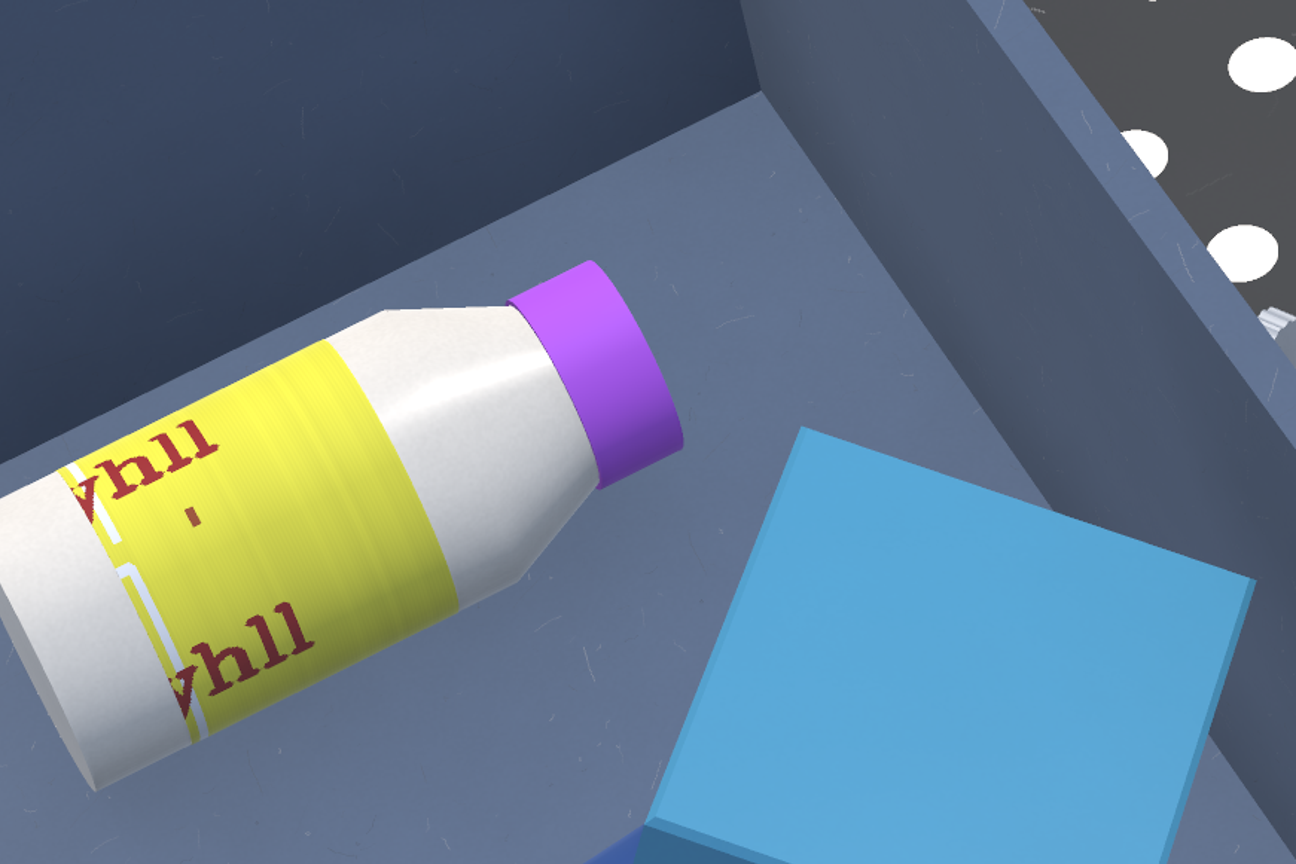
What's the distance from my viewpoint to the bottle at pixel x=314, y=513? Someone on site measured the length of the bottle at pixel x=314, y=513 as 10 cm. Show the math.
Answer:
True span ≈ 10.0 cm (given)
Endpoints: (20, 658), (647, 348)
Span in pixels = √((647 − 20)² + (658 − 348)²) = 699 px
Focal length ≈ 6790 px
Distance = focal length × true span / span in pixels = 6790 × 10.0 / 699 = 97.1 cm
